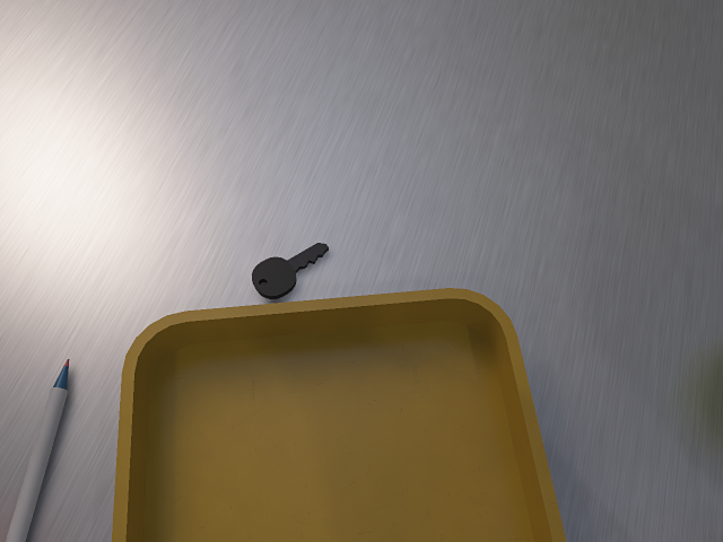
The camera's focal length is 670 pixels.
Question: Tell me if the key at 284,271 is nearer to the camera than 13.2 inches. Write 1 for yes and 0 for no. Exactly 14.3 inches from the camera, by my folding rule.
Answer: 0

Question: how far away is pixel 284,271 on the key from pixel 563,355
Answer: In the real scene, pixel 284,271 on the key and pixel 563,355 are separated by 6.1 inches, point to point.

